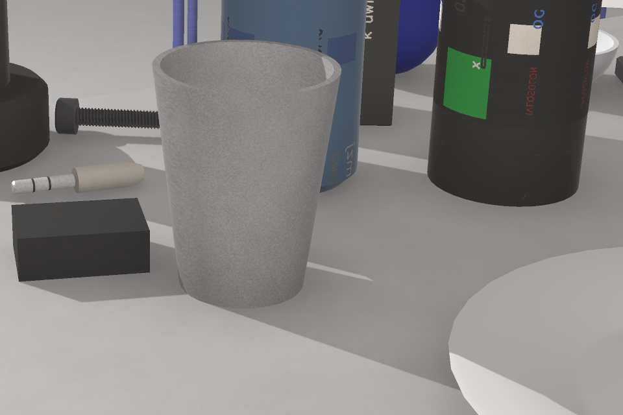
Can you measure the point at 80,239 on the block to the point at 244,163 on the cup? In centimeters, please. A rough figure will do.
Roughly 9 centimeters.
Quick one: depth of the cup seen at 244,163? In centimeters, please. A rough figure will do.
It's about 53 centimeters away.
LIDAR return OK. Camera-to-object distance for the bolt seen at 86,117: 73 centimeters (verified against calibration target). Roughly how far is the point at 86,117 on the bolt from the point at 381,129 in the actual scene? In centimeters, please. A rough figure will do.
It comes to 16 centimeters.
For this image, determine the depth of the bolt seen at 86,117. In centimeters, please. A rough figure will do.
From what you told me, 73 centimeters.
